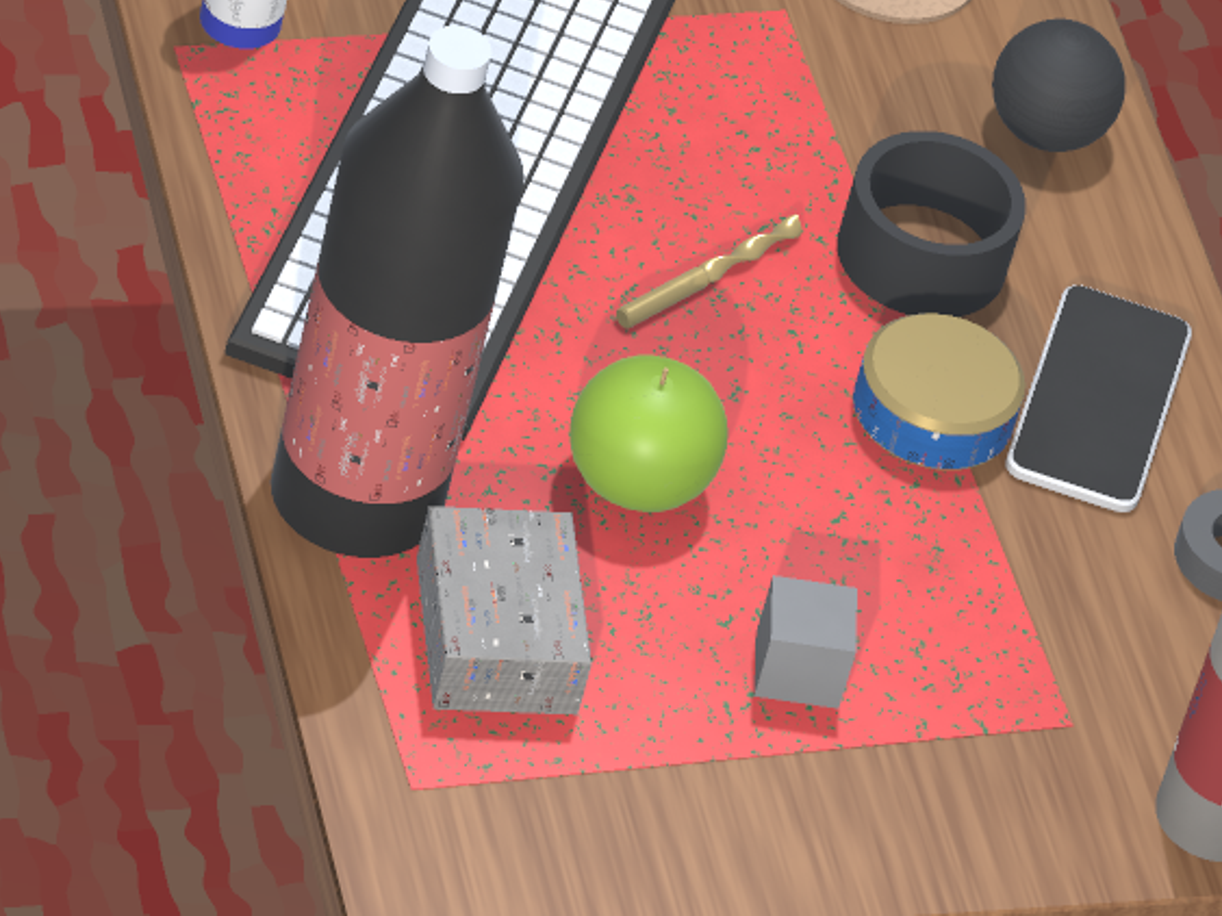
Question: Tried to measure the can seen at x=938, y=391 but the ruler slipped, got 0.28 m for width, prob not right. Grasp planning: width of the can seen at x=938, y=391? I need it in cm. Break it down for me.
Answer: Depth ≈ 368.1 cm
Edges: (860, 365), (1017, 417)
Size in the image = sqrt((1017 - 860)^2 + (417 - 365)^2) = 165 px
Focal length ≈ 7200 px
True size = depth * size in the image / focal length = 368.1 * 165 / 7200 = 8.4 cm
